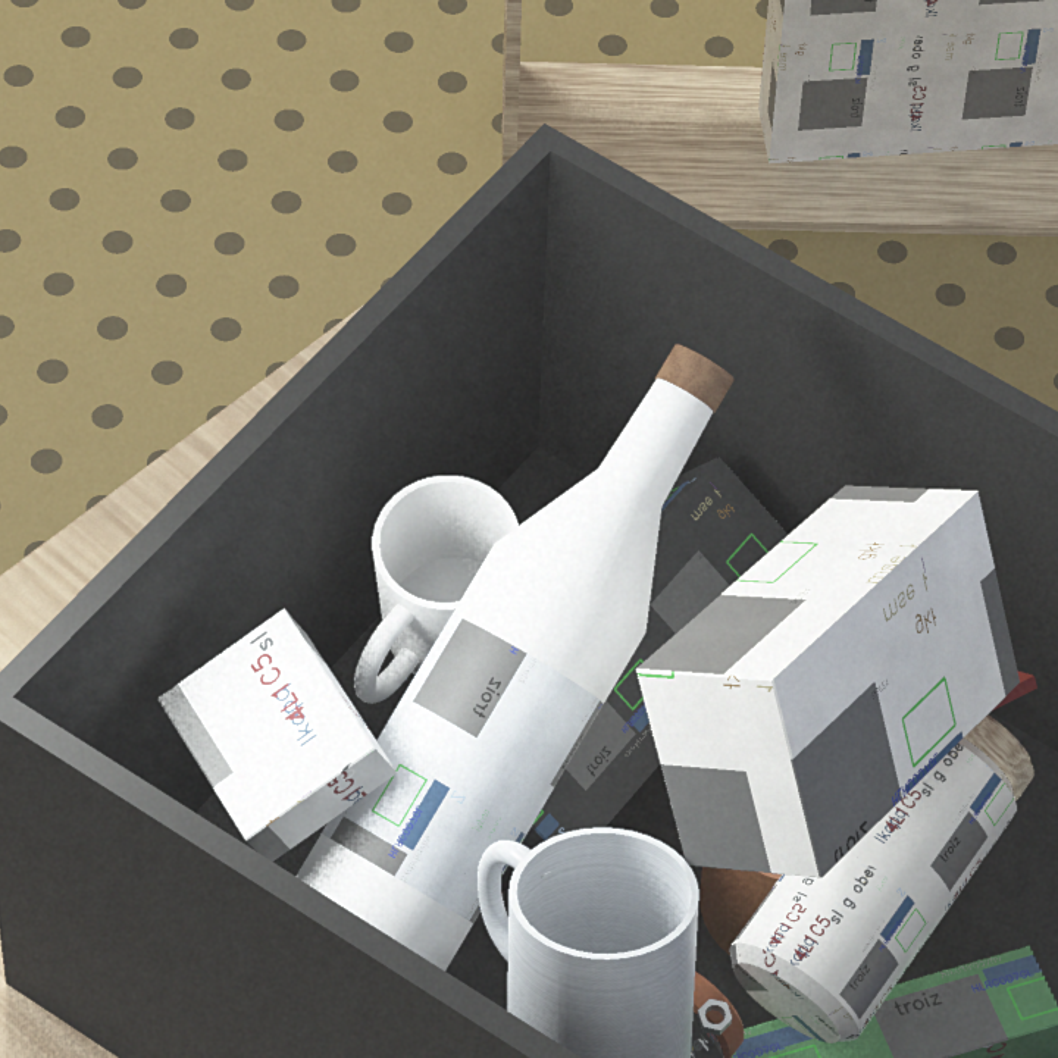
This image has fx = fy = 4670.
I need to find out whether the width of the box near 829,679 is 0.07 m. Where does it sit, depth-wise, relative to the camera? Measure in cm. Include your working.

True span ≈ 11.1 cm
Edges: (743, 576), (920, 778)
Apparent span = √((920 − 743)² + (778 − 576)²) = 269 px
Distance from the camera = focal length × true span ÷ apparent span = 4670 × 11.1 ÷ 269 = 192.7 cm
